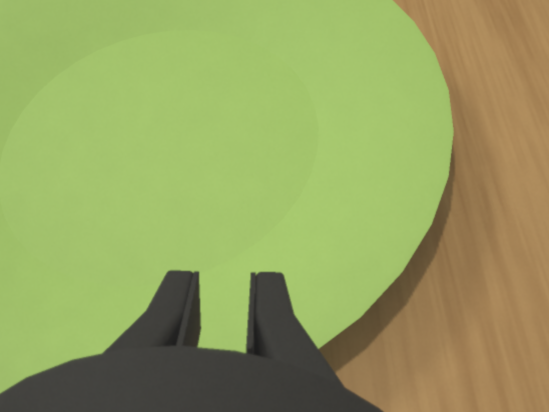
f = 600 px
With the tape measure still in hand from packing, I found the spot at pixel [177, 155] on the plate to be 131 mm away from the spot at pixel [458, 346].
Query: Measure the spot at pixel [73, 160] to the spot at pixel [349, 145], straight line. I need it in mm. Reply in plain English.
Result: 116 mm
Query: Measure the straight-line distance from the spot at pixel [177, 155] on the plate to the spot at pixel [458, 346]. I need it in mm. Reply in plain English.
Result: Based on your figure, 131 mm.
